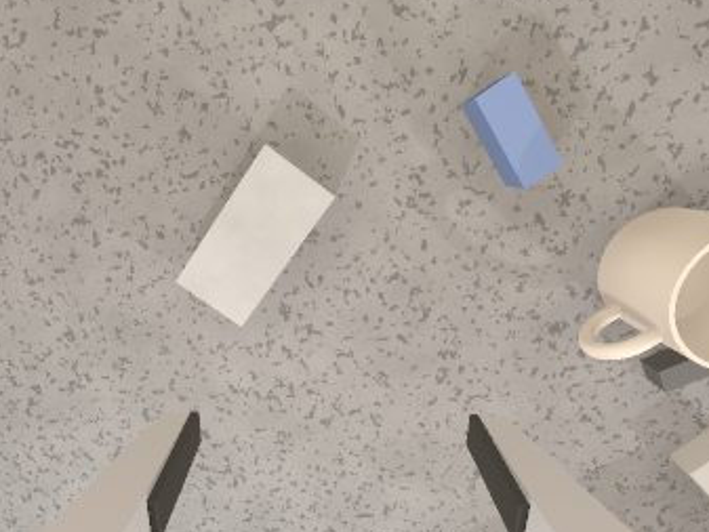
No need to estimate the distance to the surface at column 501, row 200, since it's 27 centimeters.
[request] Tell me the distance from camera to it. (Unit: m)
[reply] 0.27 metres
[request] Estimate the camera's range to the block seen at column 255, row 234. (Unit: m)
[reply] 0.241 metres
